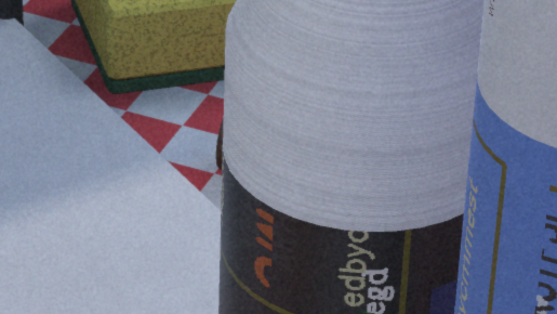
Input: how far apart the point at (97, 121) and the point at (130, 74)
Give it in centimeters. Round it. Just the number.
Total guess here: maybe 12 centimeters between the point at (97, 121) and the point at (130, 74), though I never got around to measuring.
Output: 4
